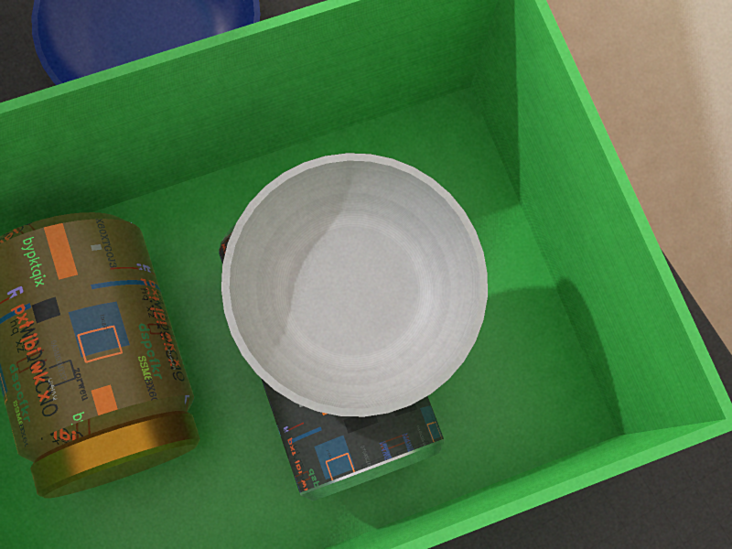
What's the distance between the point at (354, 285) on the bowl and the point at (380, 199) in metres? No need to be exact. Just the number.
0.04
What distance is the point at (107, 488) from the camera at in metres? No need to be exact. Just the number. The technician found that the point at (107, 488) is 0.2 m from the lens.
0.2
